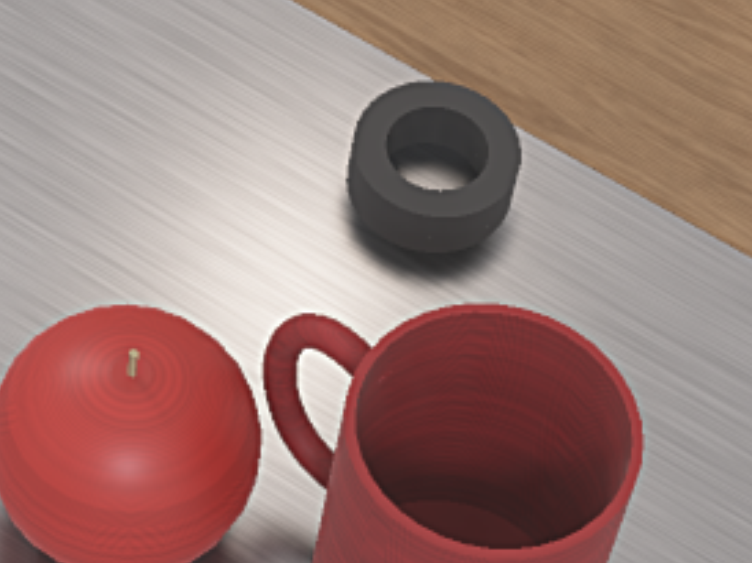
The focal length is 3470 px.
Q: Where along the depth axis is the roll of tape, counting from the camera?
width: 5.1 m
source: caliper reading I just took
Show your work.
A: 5.1 m can't be right, so I'll go by the picture.
Real size ≈ 5.1 cm
Endpoints: (351, 146), (513, 186)
Size in pixels = √((513 - 351)² + (186 - 146)²) = 167 px
Depth = focal length · real size / size in pixels = 3470 · 5.1 / 167 = 106.0 cm
